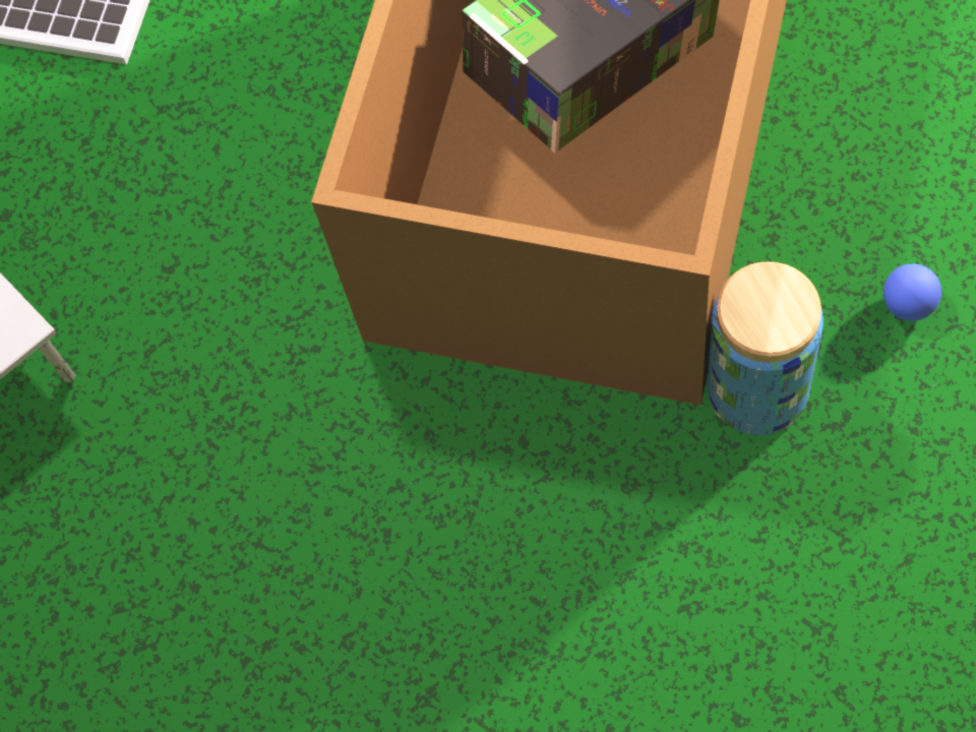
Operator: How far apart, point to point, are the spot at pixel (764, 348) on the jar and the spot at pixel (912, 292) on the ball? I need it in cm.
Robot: 18.3
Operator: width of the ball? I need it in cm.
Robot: 4.2
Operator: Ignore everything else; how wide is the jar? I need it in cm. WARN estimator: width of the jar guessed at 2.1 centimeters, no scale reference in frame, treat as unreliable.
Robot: 7.1
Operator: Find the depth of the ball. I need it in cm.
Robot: 132.8
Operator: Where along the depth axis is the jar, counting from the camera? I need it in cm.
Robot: 119.5
